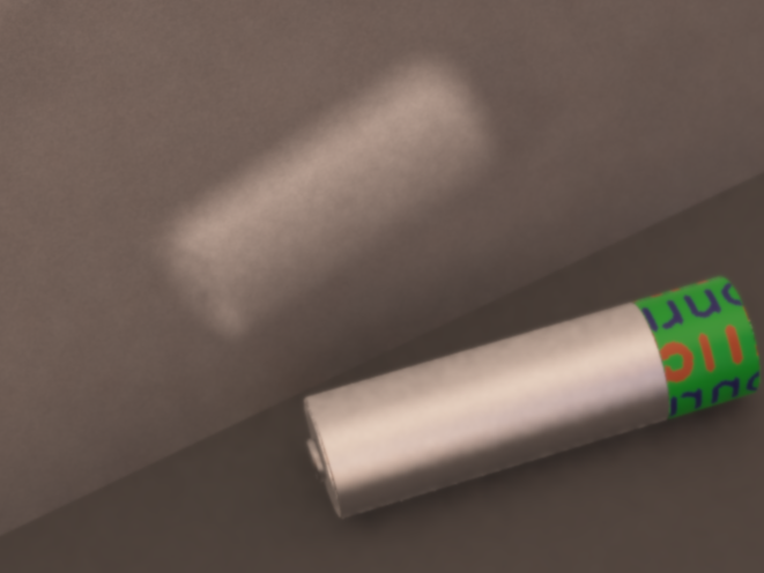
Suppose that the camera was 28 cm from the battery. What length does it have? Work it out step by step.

Depth ≈ 28.0 cm (your figure)
Edges: (311, 461), (751, 329)
Apparent size = √((751 - 311)² + (461 - 329)²) = 459 px
Focal length ≈ 2230 px
Physical size = depth · apparent size / focal length = 28.0 · 459 / 2230 = 5.8 cm
